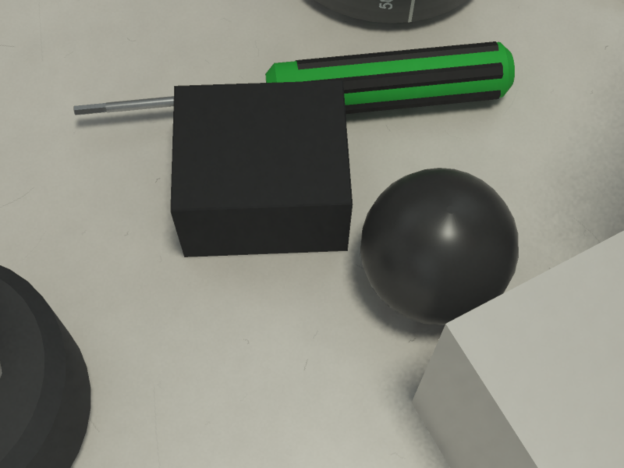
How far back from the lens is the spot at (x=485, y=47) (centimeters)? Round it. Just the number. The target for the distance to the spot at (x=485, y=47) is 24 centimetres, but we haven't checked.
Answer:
26
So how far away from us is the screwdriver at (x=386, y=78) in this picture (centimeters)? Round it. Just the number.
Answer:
26
